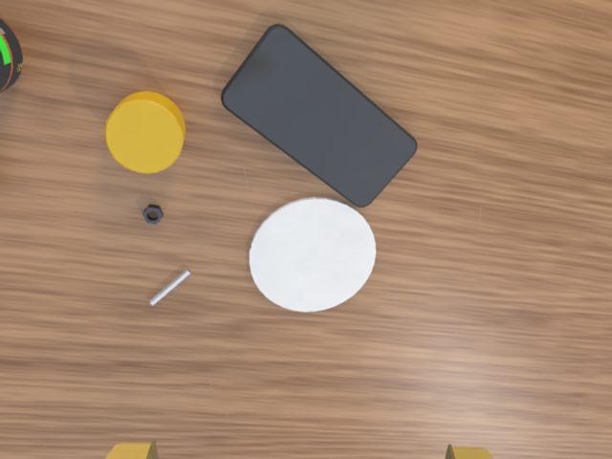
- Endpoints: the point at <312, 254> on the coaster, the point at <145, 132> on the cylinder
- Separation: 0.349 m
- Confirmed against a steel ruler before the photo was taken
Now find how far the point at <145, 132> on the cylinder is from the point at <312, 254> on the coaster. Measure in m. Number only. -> 0.349
